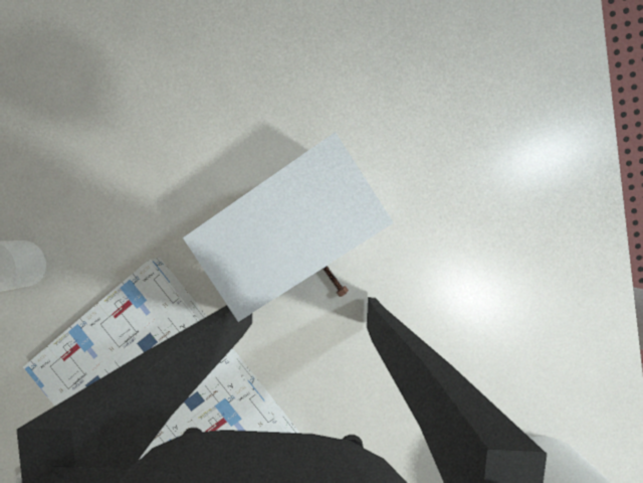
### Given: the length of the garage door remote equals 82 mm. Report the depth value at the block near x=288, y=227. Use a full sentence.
The z-distance from the camera to the block near x=288, y=227 is 112 mm.

